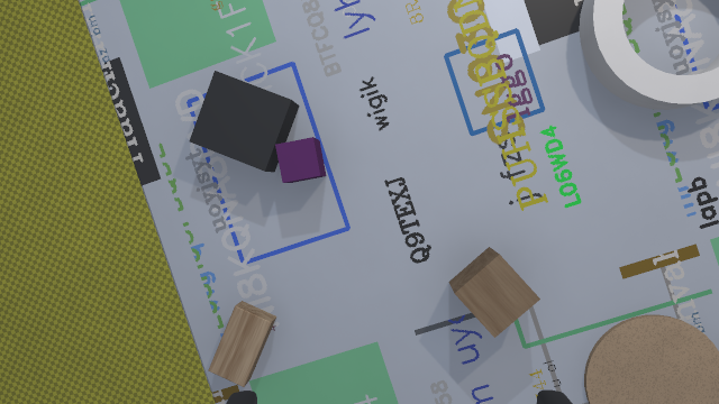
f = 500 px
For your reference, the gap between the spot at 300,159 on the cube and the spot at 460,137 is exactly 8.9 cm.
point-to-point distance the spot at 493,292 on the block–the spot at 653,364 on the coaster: 10.3 cm
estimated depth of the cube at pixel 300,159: 26.3 cm
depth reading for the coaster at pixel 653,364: 26.9 cm
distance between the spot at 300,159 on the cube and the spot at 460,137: 8.9 cm
